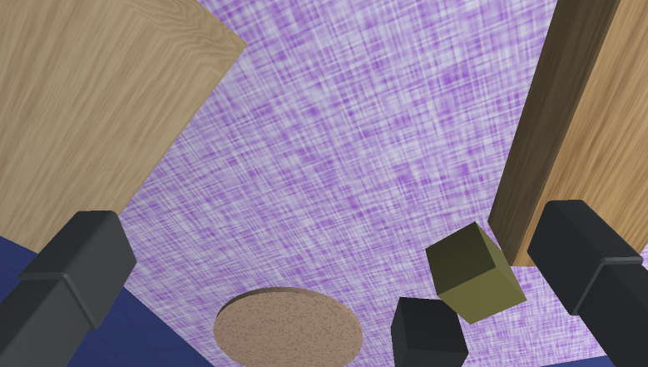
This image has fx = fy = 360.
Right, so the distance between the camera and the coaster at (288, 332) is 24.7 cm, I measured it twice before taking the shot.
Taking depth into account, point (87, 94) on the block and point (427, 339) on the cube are 19.9 cm apart.
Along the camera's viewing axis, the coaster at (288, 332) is 24.7 cm out.
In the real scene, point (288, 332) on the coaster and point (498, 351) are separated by 15.3 cm, point to point.
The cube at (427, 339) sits 20.3 cm from the camera.
